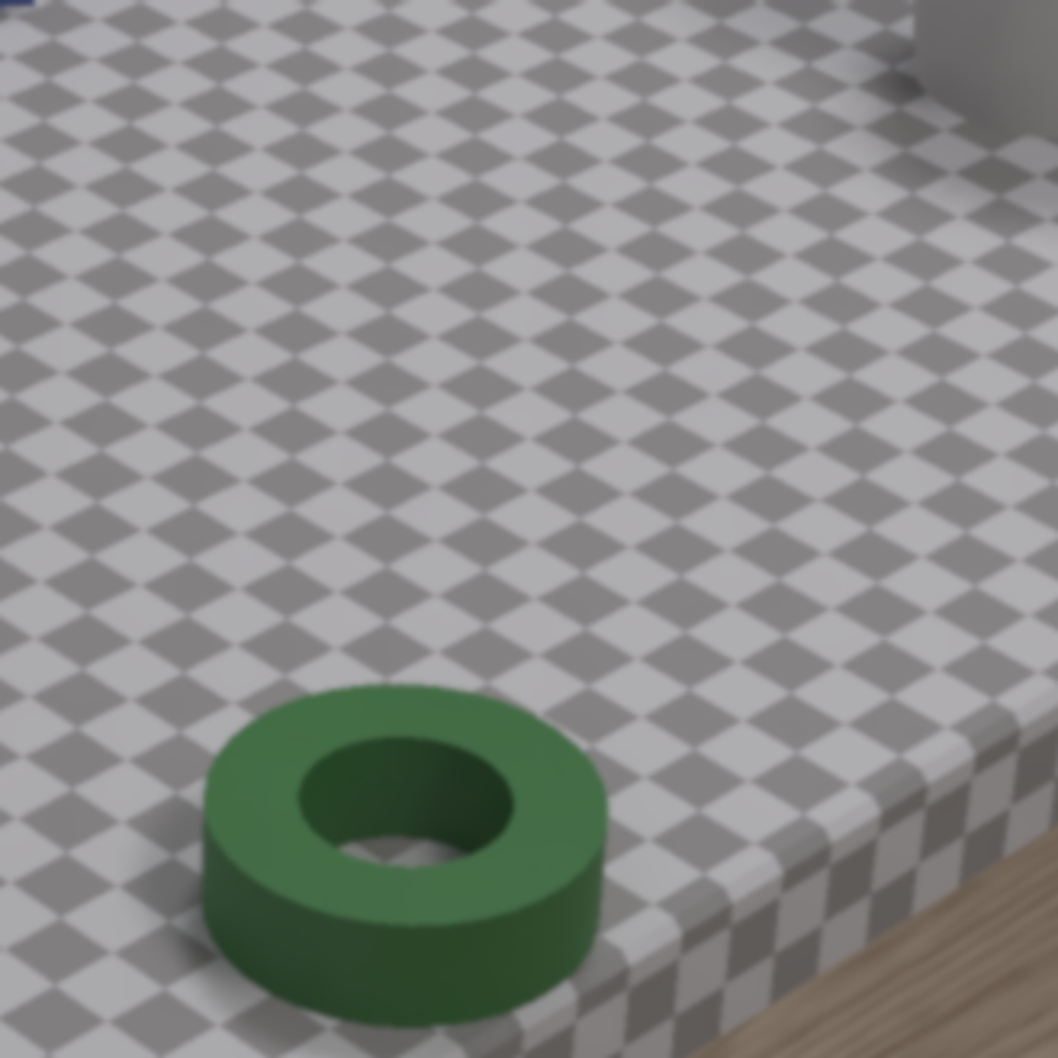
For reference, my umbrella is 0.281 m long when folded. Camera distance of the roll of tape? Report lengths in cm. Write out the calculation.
Real size ≈ 5.8 cm
Edge pixels: (204, 855), (602, 855)
Apparent size = 602 - 204 = 398 px
Focal length ≈ 5170 px
Distance = focal length * real size / apparent size = 5170 * 5.8 / 398 = 75.3 cm
